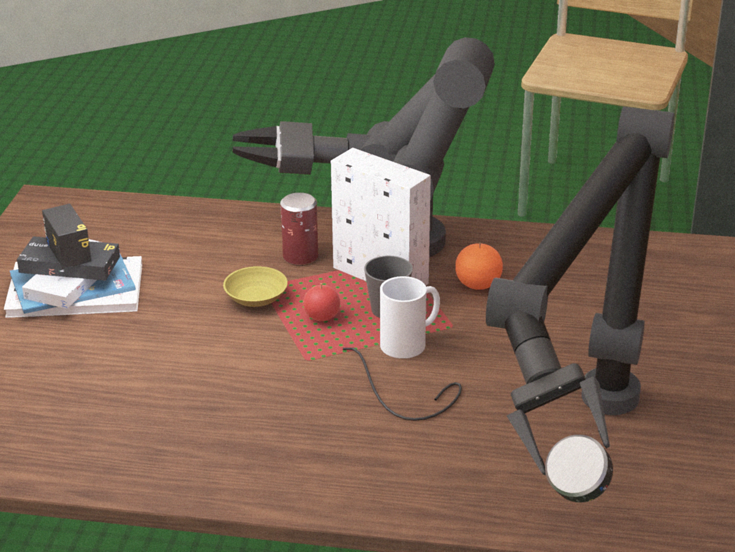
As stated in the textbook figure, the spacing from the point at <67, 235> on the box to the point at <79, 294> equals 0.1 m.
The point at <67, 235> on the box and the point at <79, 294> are 0.1 m apart.
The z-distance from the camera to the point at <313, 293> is 2.2 m.
